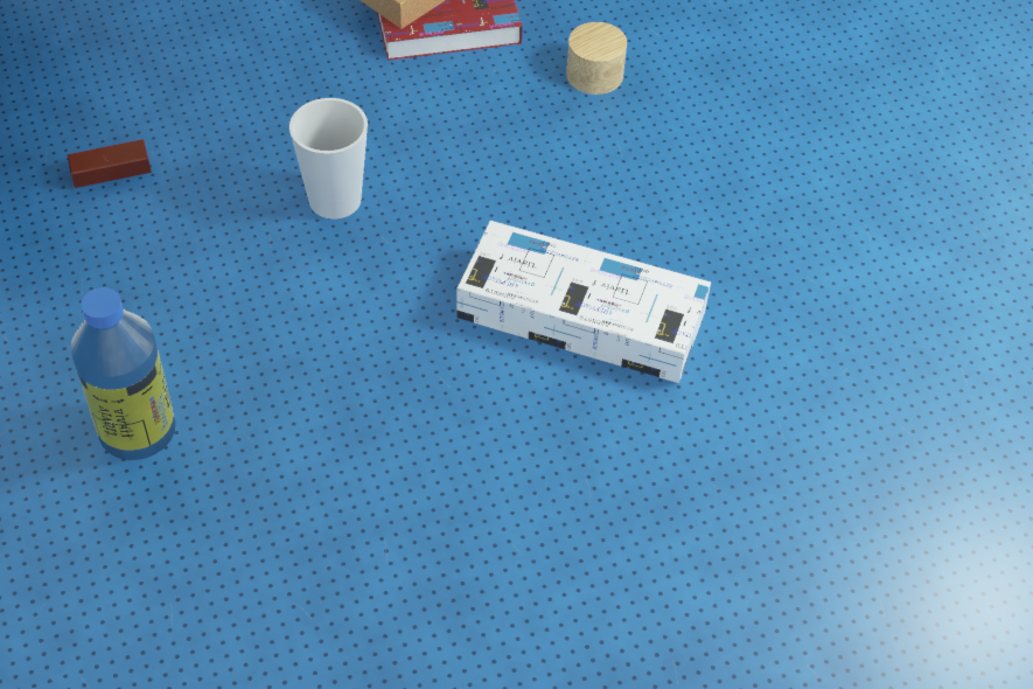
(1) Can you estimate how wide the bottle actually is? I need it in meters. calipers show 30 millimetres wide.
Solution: 0.03 meters
